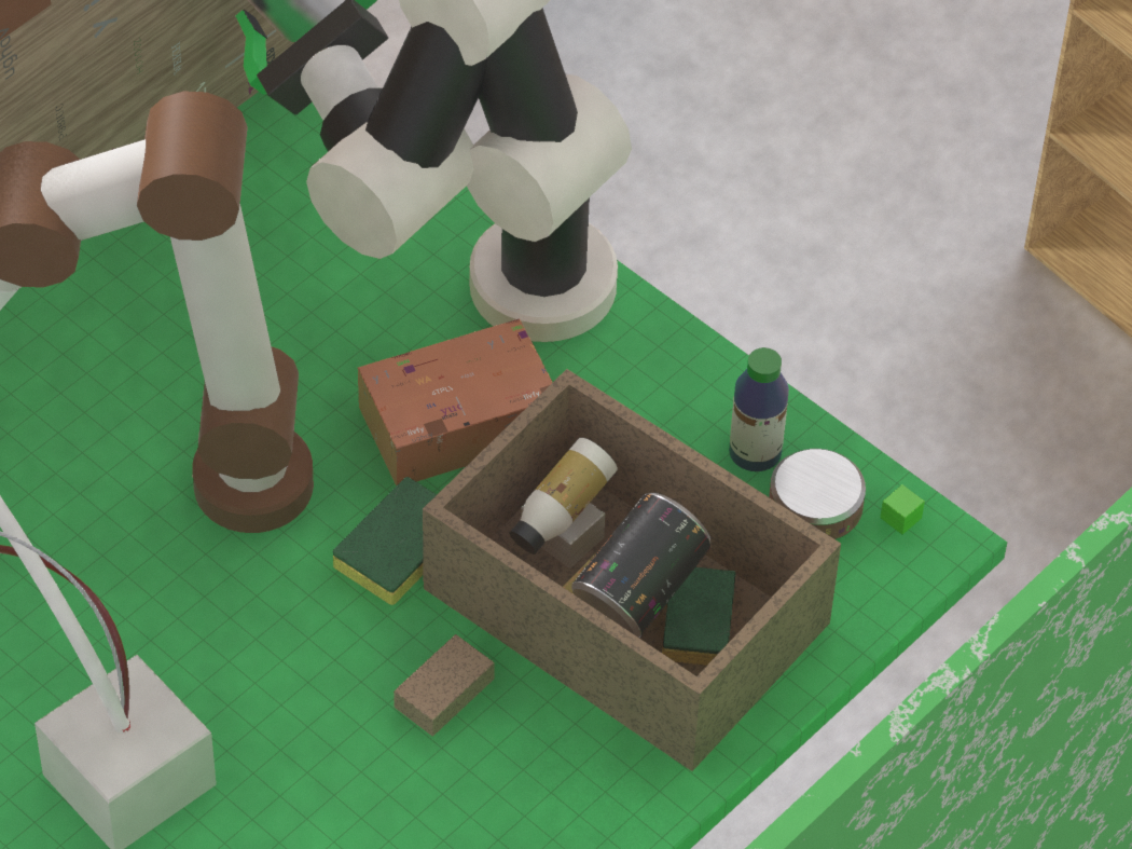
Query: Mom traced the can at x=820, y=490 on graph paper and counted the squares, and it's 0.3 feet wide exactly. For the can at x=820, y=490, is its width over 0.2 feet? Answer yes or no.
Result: yes
